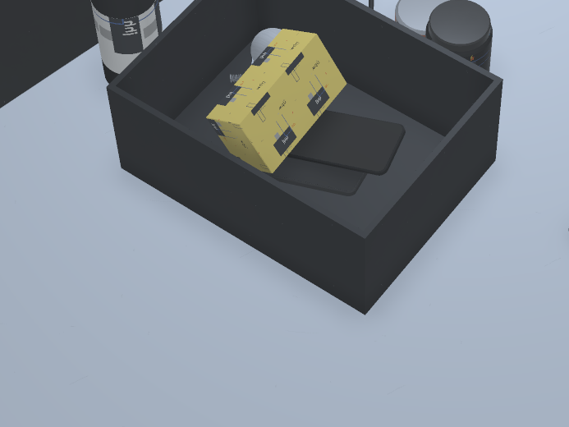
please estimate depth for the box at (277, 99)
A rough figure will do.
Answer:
The depth is 229 centimetres.
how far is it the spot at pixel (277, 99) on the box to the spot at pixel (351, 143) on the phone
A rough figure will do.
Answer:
~11 centimetres
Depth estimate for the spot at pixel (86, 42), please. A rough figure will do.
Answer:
Depth: 373 centimetres.
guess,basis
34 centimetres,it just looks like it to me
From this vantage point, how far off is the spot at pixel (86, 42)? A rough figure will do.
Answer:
The spot at pixel (86, 42) sits about 373 centimetres away.
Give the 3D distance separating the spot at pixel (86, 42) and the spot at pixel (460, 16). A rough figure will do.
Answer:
Straight line: 140 centimetres.
